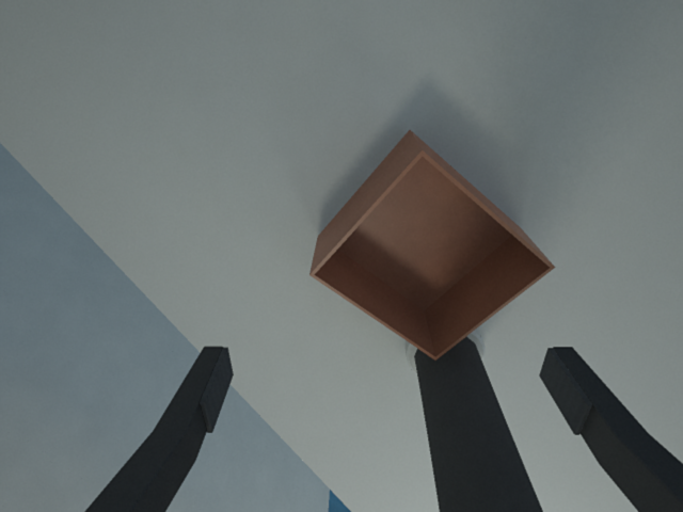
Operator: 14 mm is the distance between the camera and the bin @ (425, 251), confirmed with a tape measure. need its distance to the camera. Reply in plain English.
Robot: 14 mm can't be right. It looks like about 390 mm.
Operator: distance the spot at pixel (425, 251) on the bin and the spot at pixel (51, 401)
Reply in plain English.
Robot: Straight line: 510 mm.
